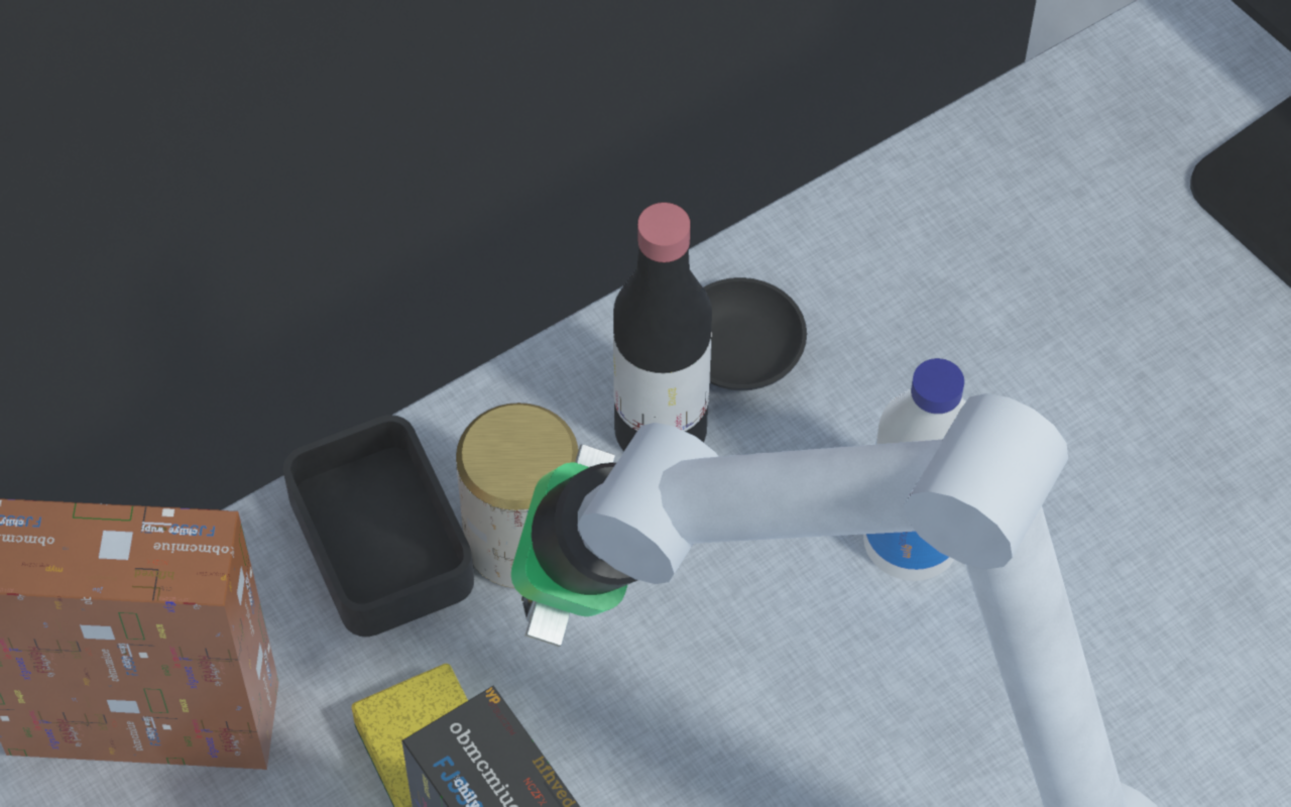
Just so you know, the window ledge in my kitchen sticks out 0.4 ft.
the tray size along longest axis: 0.4 ft
